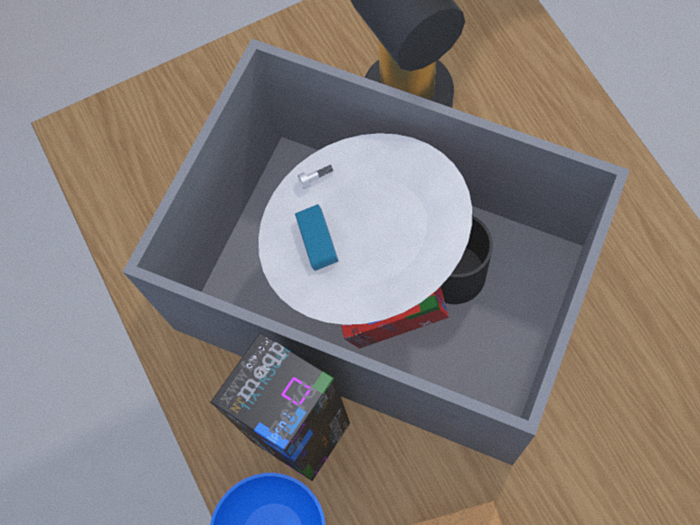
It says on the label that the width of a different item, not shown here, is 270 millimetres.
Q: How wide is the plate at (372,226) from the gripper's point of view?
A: About 205 millimetres
